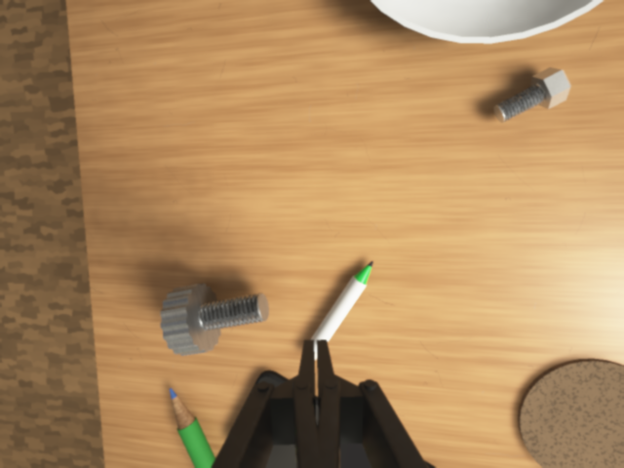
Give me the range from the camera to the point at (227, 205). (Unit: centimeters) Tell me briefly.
Roughly 26.3 cm.
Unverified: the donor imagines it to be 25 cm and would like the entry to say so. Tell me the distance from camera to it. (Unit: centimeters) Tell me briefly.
Around 26.3 cm.
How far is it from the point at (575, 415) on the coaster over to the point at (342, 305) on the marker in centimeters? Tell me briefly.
About 16.7 cm, straight-line.
